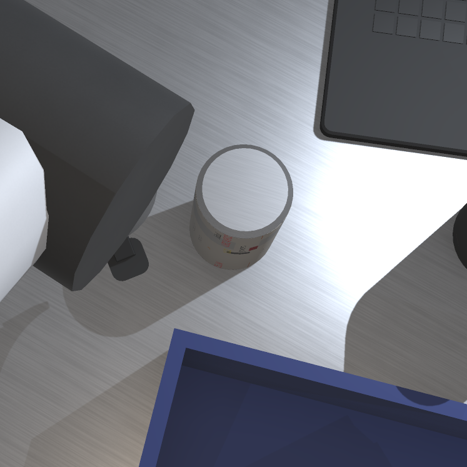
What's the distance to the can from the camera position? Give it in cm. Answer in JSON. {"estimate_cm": 70.2}
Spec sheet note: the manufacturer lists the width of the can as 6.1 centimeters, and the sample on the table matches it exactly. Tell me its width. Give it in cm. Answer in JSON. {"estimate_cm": 6.1}
